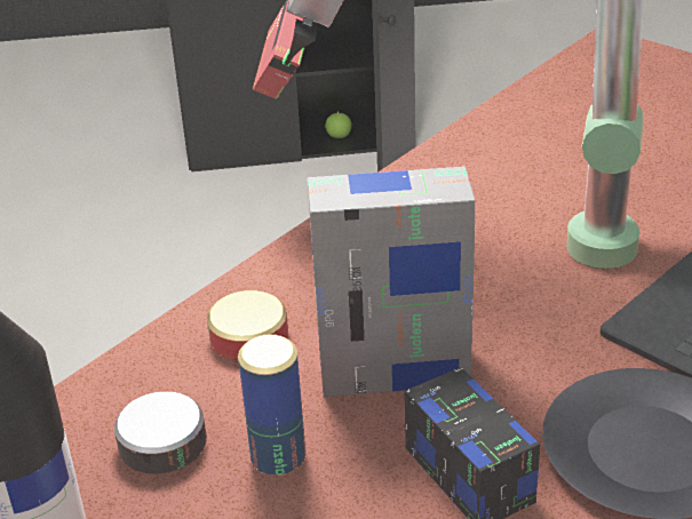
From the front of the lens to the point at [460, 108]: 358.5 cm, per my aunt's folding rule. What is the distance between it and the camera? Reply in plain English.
That's given as 358.5 cm.
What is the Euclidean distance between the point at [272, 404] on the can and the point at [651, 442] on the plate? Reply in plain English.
38.5 cm
